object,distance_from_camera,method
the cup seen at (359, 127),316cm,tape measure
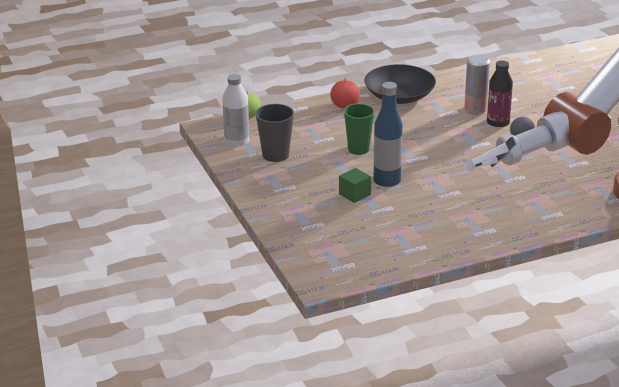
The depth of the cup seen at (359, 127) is 316cm.
